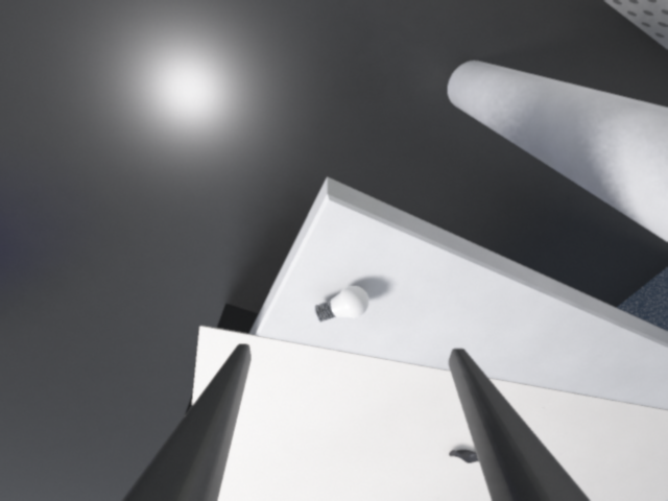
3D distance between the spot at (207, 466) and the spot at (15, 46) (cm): 92.5
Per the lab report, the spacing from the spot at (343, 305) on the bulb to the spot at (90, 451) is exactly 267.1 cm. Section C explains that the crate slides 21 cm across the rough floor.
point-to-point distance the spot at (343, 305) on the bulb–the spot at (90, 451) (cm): 267.1
